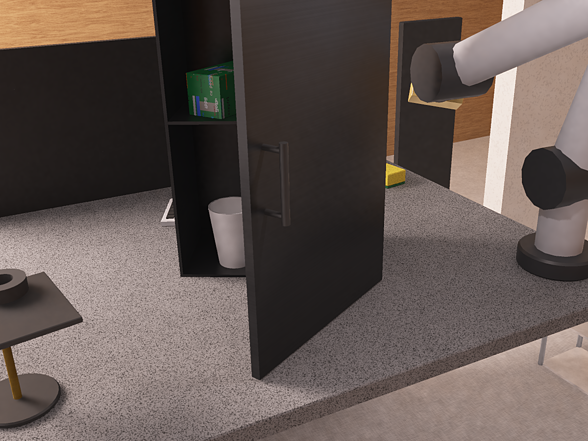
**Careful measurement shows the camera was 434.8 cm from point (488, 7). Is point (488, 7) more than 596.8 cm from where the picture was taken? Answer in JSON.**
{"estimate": false}

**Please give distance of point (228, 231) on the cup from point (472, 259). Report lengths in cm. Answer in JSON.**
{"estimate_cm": 44.8}

